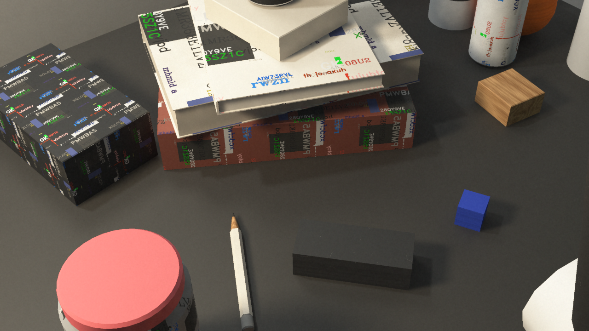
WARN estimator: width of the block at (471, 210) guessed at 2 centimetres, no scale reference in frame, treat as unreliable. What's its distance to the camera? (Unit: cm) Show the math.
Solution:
True size ≈ 2.4 cm
Edges: (457, 206), (485, 214)
Size in pixels = √((485 - 457)² + (214 - 206)²) = 29 px
Focal length ≈ 720 px
Distance from the camera = focal length · true size / size in pixels = 720 · 2.4 / 29 = 59.6 cm
